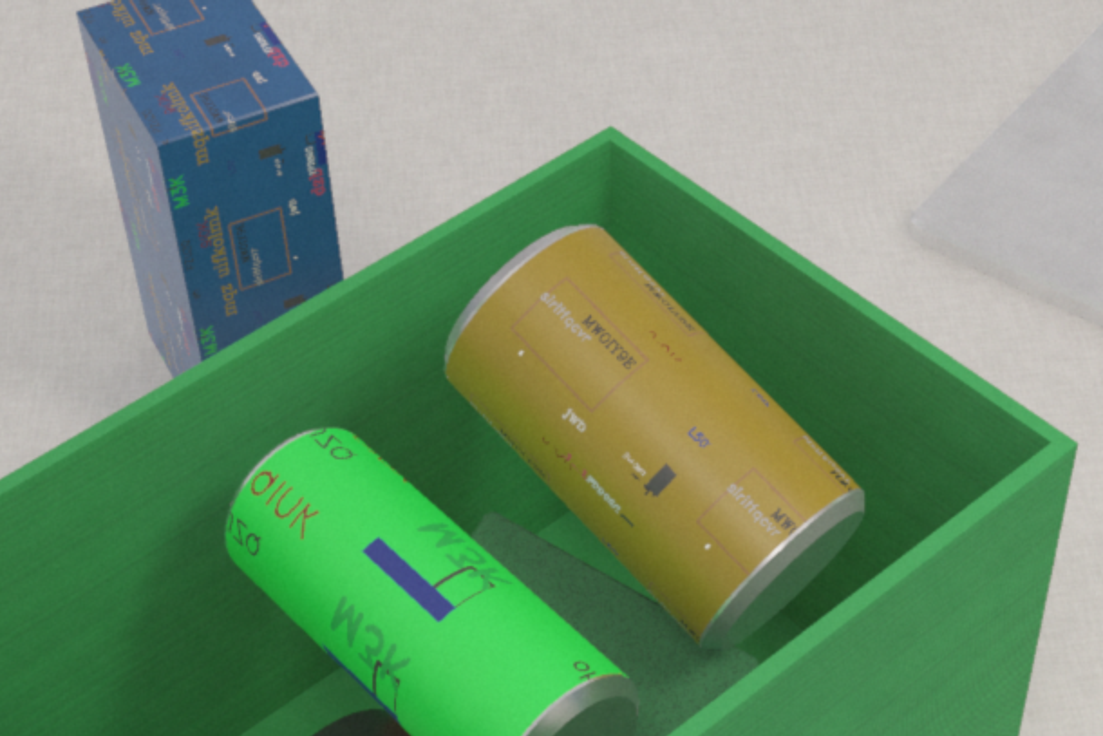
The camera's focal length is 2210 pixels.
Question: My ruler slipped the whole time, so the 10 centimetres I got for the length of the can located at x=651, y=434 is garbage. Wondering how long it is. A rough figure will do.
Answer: Around 13 centimetres.

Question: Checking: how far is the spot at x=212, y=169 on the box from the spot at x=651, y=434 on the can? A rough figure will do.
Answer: Around 22 centimetres.

